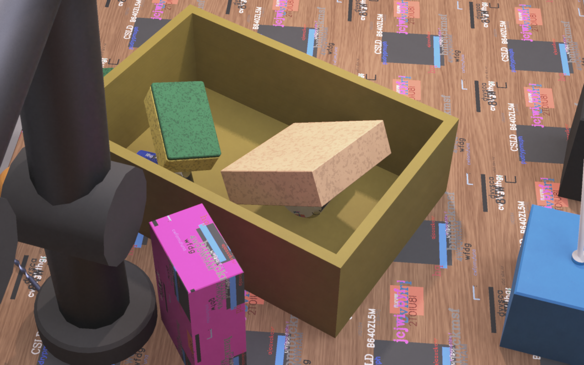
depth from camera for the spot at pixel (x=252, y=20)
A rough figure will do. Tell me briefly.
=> About 150 cm from the camera.
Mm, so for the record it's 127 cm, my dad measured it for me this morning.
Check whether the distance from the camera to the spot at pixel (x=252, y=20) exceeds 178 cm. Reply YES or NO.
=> NO
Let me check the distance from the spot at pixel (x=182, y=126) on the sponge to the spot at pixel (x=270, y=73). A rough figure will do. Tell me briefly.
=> I get 14 cm.
